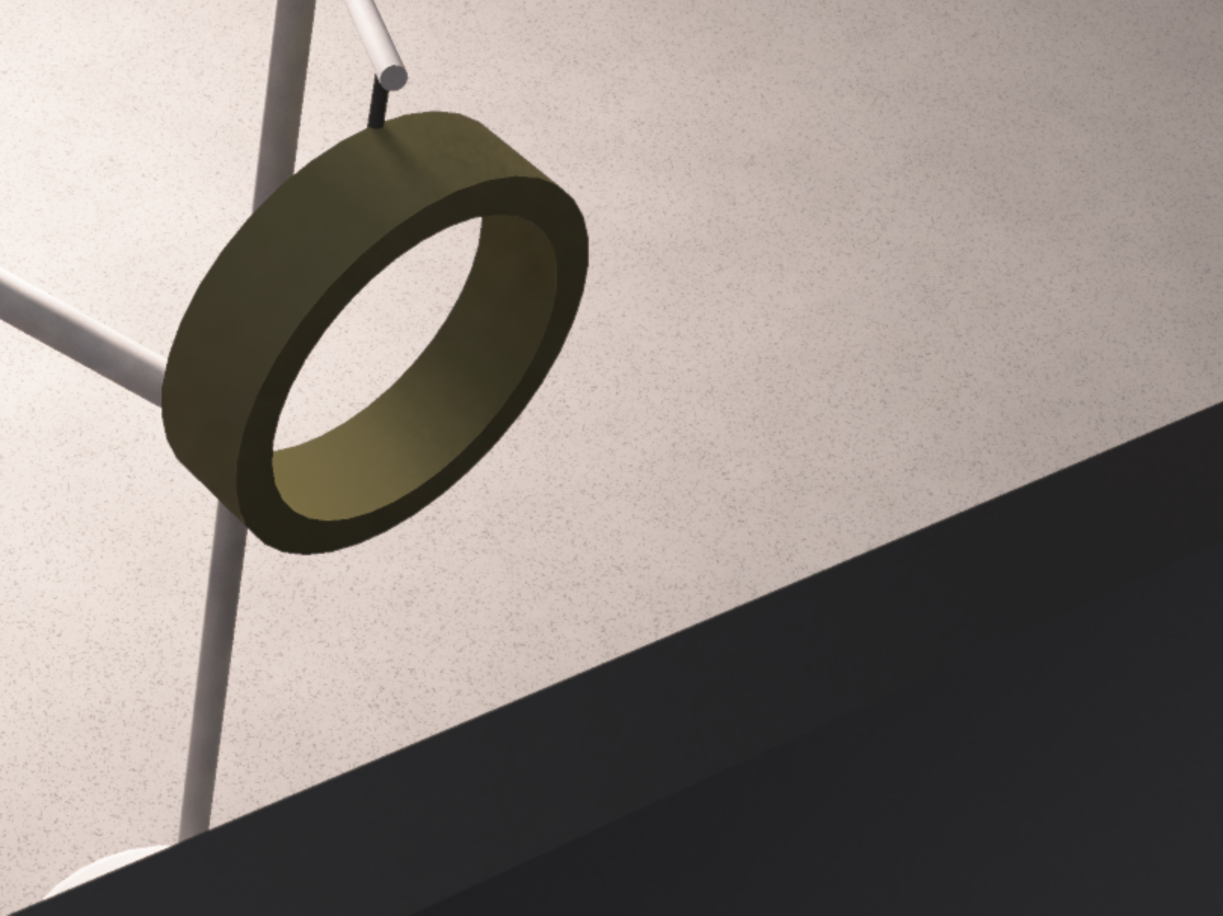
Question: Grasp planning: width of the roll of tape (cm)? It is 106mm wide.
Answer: 10.6 cm.

